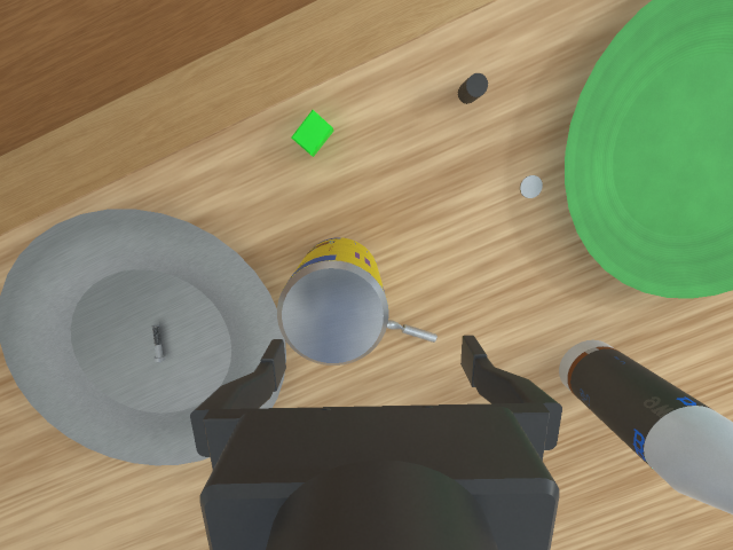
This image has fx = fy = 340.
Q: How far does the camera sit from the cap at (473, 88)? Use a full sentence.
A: The distance from the camera to the cap at (473, 88) is 27.3 cm.
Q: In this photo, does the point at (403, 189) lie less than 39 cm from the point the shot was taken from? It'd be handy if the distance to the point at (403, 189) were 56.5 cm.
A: Yes.
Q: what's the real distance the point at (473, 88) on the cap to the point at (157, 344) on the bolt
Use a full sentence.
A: The 3D distance between the point at (473, 88) on the cap and the point at (157, 344) on the bolt comes to 36.1 cm.
